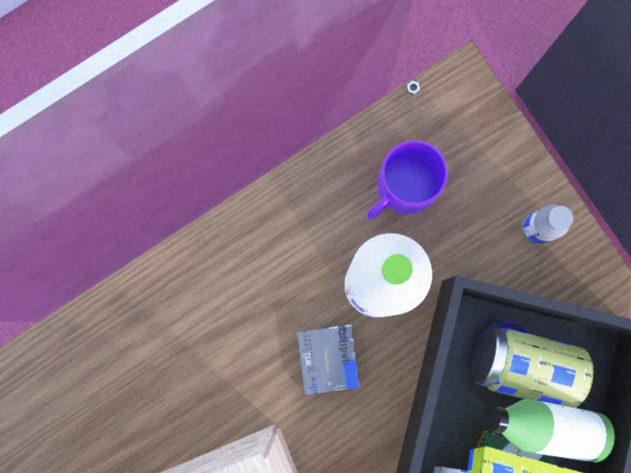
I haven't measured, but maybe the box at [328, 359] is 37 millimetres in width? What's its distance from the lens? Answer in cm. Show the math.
Physical size ≈ 7.2 cm
Opposite edges: (300, 363), (355, 356)
Size in the image = √((355 - 300)² + (363 - 356)²) = 55 px
Focal length ≈ 840 px
Depth = focal length · physical size / size in the image = 840 · 7.2 / 55 = 110.0 cm
